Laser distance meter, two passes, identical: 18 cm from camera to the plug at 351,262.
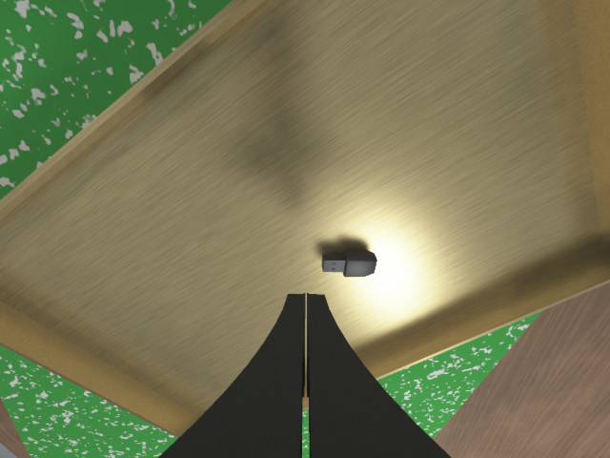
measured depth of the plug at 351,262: 18 cm.
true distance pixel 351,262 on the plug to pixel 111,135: 14.6 cm.
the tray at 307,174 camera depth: 16.3 cm.
